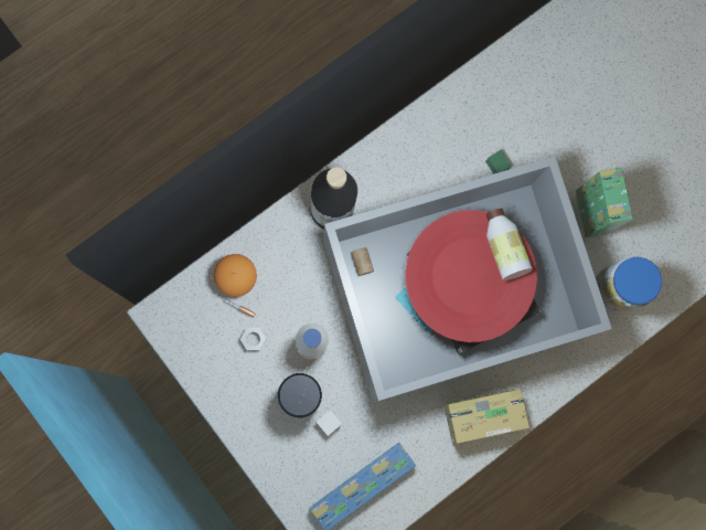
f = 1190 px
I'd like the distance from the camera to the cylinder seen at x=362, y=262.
2.08 m
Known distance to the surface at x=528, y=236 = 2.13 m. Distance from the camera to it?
2.13 m
